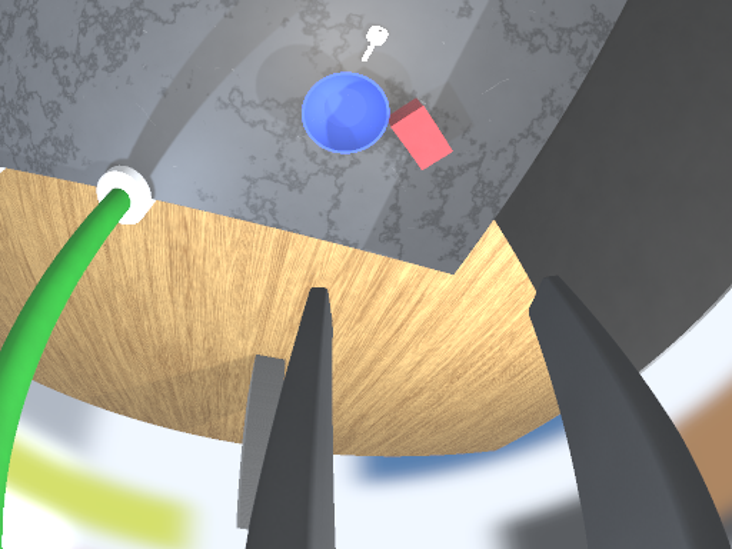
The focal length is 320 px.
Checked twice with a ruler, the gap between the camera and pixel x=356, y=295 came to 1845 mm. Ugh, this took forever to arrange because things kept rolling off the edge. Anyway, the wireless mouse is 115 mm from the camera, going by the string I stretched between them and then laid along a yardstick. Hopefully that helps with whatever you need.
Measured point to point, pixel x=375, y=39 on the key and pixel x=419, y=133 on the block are 116 mm apart.
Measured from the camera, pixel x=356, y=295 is 1845 mm away.
